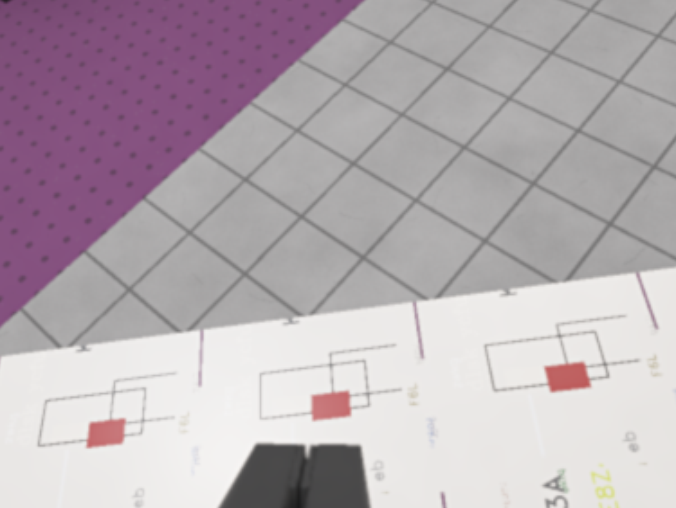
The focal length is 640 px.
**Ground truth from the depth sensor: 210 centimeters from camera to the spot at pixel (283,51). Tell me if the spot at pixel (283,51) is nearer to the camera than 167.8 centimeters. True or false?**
false

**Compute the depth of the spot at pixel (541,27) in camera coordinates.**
43 centimeters

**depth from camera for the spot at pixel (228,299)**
35.7 centimeters

